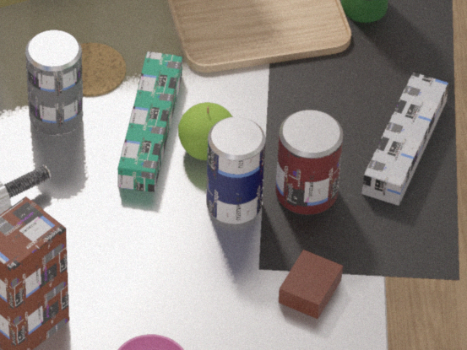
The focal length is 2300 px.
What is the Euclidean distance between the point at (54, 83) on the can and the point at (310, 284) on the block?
1.3 feet
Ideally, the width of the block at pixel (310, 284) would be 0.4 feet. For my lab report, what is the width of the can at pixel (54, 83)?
0.2 feet
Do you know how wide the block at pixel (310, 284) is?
0.2 feet
